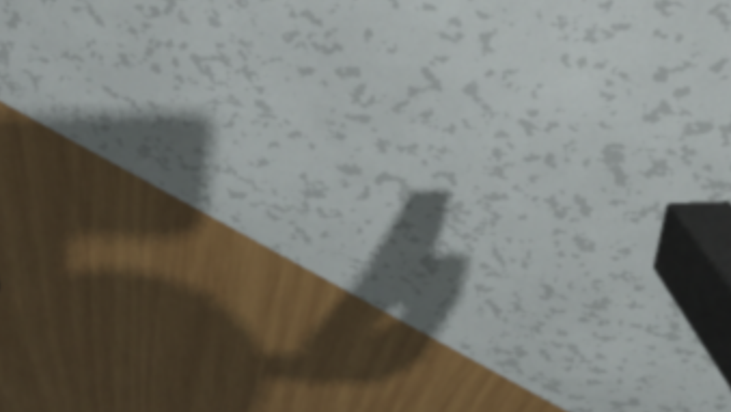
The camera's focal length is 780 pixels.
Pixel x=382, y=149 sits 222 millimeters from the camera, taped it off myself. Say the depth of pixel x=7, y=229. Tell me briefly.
It's 296 millimeters away.
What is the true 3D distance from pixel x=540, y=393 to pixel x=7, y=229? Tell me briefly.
Straight line: 211 millimeters.
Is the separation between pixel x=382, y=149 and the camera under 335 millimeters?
yep
